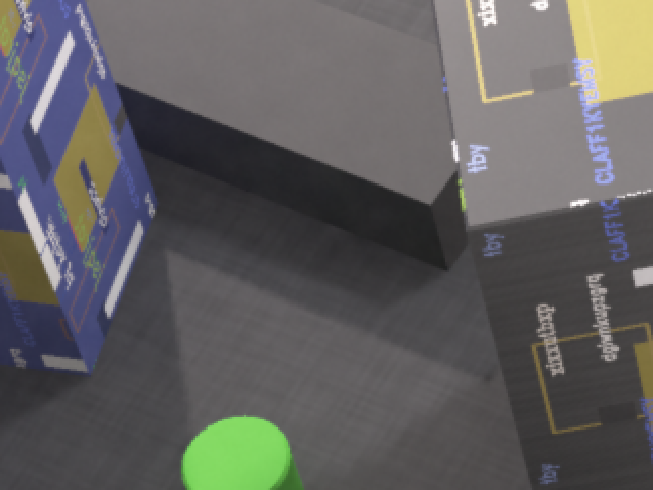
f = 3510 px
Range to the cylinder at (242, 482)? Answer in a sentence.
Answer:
The camera sees the cylinder at (242, 482) at a depth of 94.6 cm.
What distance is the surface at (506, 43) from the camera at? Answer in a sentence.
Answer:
The range from the camera to the surface at (506, 43) is 82.9 cm.
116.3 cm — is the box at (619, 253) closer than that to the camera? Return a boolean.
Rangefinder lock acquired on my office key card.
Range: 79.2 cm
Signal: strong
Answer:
True.
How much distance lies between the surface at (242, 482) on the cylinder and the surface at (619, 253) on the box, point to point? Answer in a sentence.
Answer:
From the surface at (242, 482) on the cylinder to the surface at (619, 253) on the box it is 17.6 cm.
